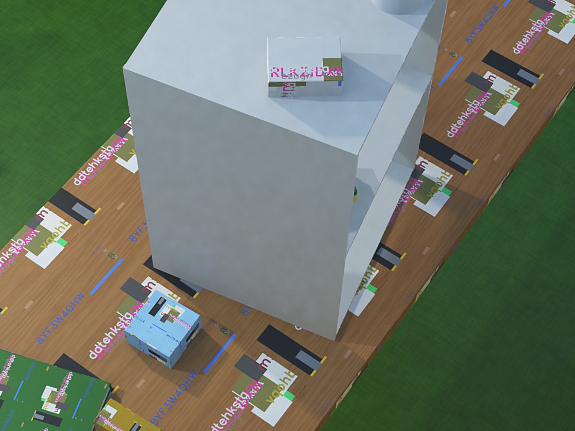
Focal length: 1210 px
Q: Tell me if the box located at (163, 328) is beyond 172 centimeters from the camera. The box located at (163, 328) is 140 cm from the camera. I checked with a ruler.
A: no
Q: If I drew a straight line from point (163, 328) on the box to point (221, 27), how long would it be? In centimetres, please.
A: about 40 centimeters
